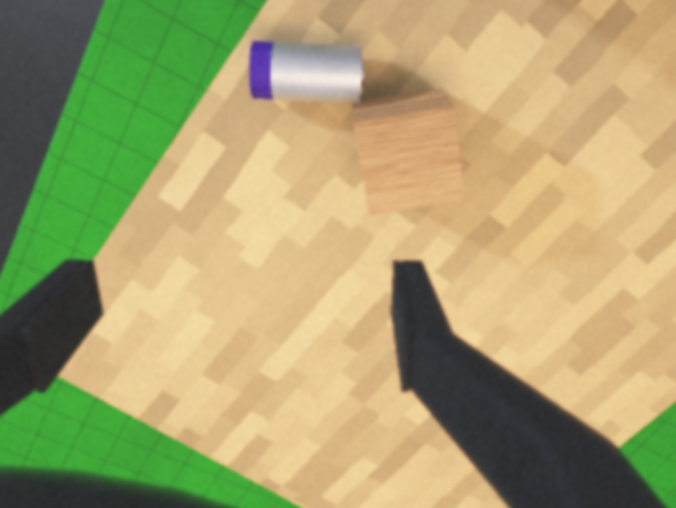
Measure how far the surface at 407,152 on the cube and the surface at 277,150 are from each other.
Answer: 0.076m
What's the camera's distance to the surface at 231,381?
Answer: 0.349m
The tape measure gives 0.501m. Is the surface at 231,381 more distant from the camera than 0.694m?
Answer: no
